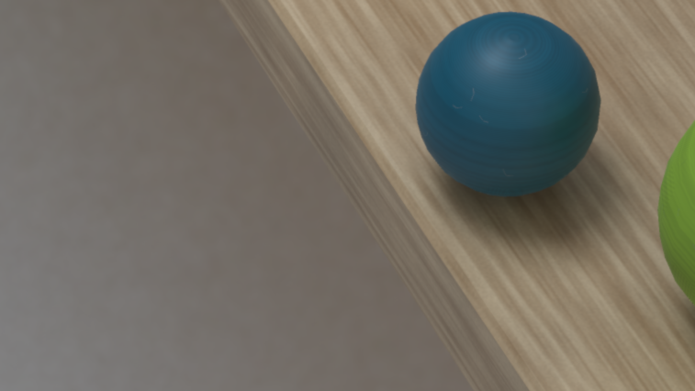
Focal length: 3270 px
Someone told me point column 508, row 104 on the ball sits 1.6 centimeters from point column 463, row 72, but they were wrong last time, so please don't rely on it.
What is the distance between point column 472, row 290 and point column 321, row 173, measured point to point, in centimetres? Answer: 87.9
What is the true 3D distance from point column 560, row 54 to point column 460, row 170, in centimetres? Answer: 3.5
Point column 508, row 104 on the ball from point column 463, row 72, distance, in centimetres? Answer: 1.3
